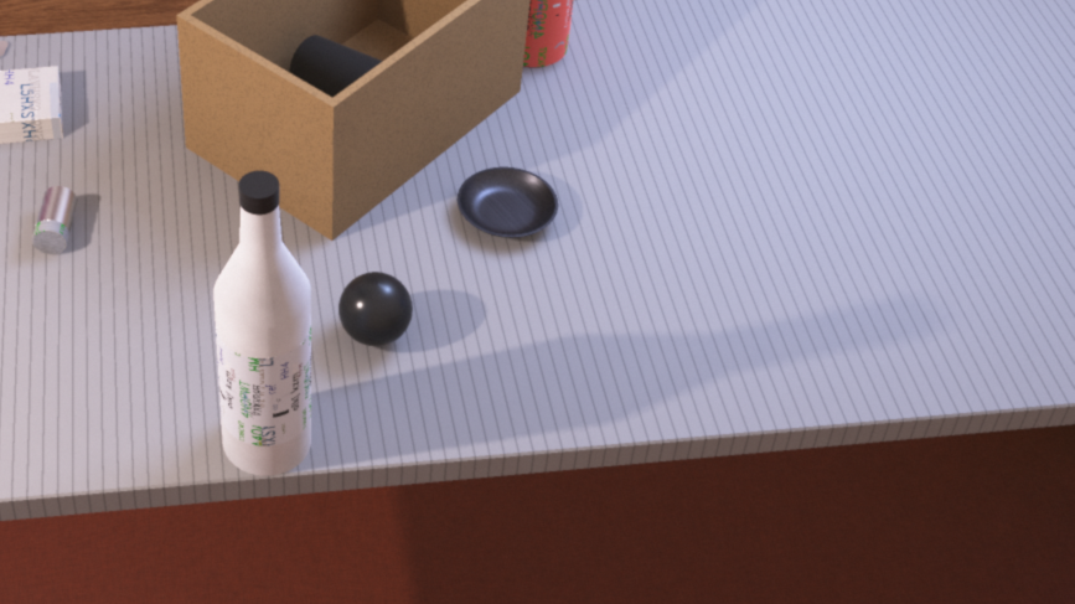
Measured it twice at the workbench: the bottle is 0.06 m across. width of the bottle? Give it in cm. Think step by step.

Real size ≈ 6.0 cm (from the question)
No estimate is needed, so the answer is 6.0 cm.
